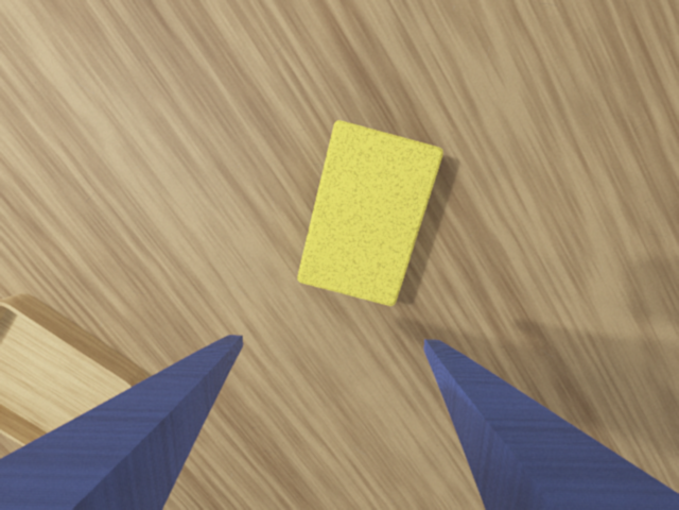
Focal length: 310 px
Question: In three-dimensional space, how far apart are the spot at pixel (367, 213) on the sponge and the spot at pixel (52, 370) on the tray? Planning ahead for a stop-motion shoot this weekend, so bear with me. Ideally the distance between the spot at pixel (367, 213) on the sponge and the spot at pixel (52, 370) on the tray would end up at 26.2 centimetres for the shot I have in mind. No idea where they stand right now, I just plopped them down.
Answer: roughly 30.5 centimetres

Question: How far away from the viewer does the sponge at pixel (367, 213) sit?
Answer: roughly 21 centimetres

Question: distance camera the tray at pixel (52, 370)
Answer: roughly 26.9 centimetres

